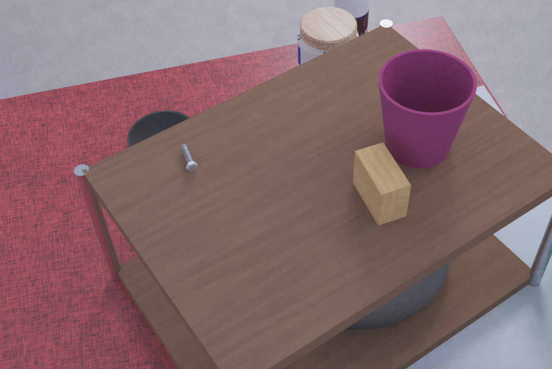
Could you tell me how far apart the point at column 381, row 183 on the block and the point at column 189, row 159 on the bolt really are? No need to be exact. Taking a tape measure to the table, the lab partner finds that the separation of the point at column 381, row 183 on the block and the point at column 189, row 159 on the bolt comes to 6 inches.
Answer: 6 inches
